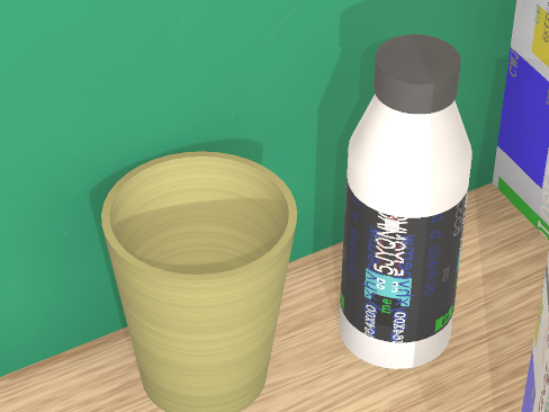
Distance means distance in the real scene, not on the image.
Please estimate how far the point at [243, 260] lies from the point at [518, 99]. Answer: Between the point at [243, 260] and the point at [518, 99], the distance is 145mm.
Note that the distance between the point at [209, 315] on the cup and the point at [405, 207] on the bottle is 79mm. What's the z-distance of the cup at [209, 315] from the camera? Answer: Relative to the camera, the cup at [209, 315] sits at a depth of 544mm.
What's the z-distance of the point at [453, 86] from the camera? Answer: The point at [453, 86] sits 540mm from the camera.
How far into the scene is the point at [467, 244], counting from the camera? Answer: Along the camera's viewing axis, the point at [467, 244] is 666mm out.
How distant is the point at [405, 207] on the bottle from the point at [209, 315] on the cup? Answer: The point at [209, 315] on the cup and the point at [405, 207] on the bottle are 79mm apart.
